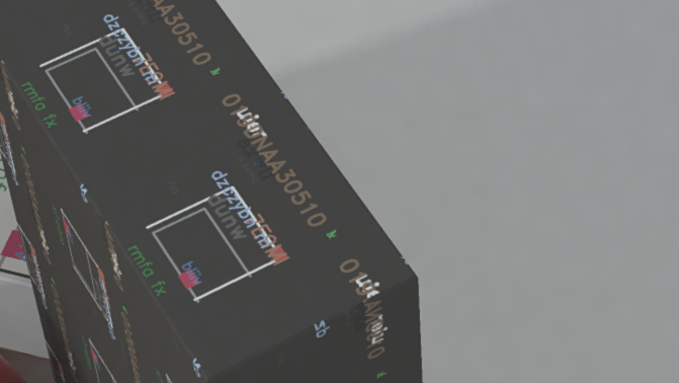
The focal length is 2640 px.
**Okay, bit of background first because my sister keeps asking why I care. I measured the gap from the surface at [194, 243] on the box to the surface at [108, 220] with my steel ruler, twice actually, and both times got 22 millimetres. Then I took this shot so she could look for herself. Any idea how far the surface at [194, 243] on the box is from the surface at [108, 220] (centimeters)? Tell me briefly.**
It's 2.2 cm.

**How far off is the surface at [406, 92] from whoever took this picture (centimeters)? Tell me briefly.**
The depth is 184.1 cm.

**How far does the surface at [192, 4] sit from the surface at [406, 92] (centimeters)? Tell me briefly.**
It comes to 117.8 cm.

